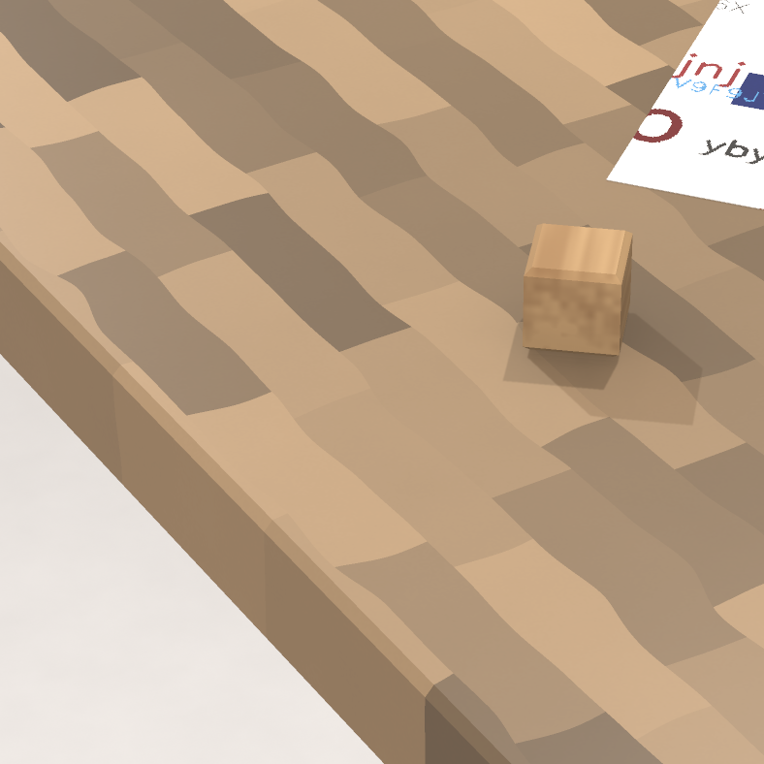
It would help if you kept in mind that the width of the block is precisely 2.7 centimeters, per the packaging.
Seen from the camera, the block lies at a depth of 96.3 centimeters.
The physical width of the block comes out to 2.7 centimeters.
